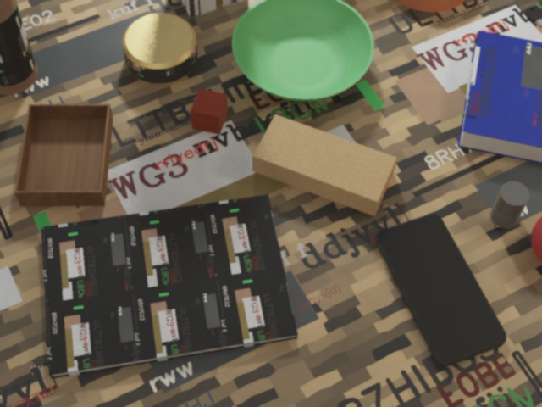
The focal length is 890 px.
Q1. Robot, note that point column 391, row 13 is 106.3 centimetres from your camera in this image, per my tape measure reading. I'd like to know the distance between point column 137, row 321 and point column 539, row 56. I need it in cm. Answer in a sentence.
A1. I get 53.2 centimetres.

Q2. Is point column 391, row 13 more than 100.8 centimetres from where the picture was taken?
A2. Yes

